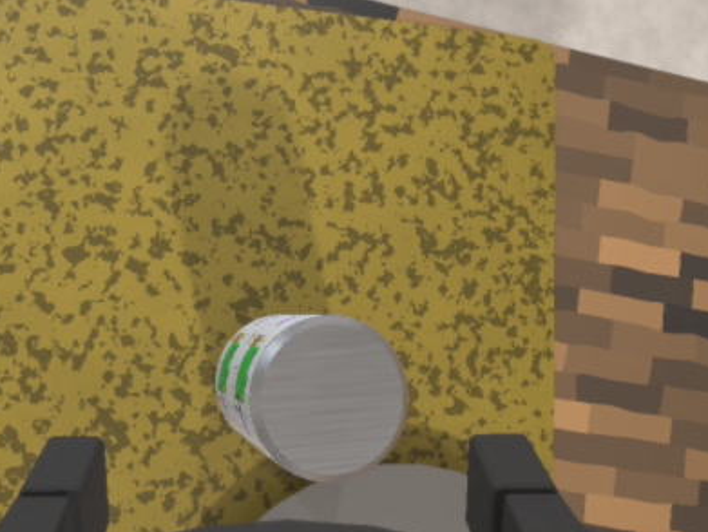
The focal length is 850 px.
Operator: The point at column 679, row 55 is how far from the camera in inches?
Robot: The depth is 60.3in.
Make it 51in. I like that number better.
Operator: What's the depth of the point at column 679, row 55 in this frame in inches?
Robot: 60.3in from the camera.
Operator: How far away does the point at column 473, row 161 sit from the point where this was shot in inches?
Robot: 21in.
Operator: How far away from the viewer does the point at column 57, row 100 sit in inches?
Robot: Approximately 18in.
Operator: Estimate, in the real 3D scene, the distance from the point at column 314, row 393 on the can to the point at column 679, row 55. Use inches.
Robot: Estimated: 53.6in.
